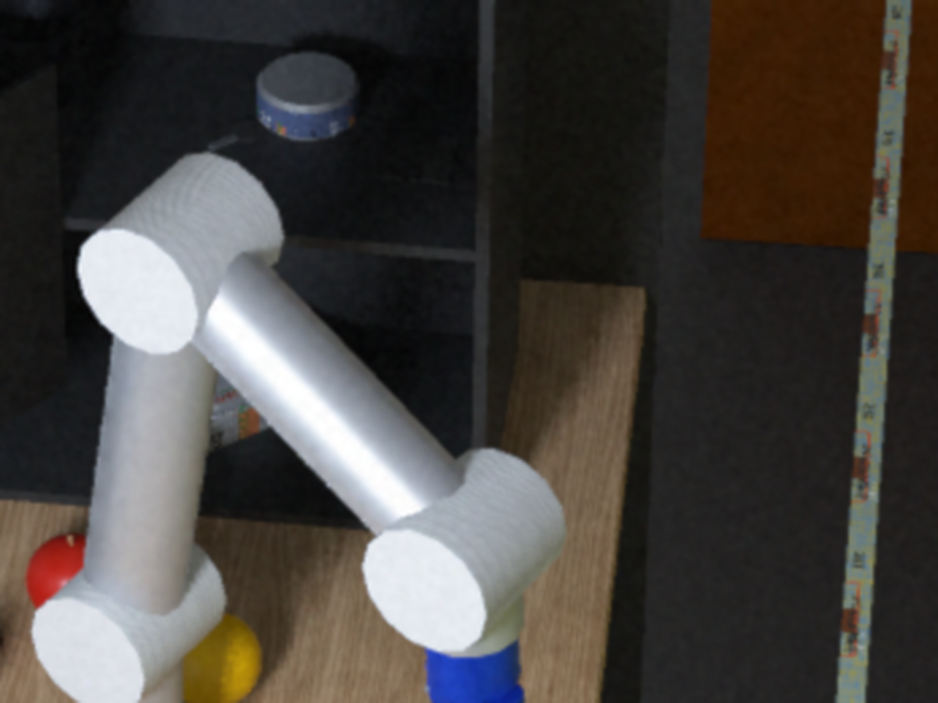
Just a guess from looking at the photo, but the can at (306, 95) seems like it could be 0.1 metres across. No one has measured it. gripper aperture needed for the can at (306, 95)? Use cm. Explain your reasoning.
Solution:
Depth: about 506.2 cm
Endpoints: (258, 97), (358, 97)
Size in the image = 358 - 258 = 100 px
Focal length: about 6120 px
Real size = depth * size in the image / focal length = 506.2 * 100 / 6120 = 8.3 cm
